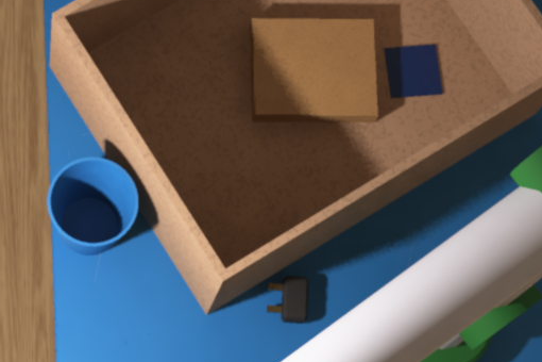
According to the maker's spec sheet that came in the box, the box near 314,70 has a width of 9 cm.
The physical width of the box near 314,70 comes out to 9 cm.
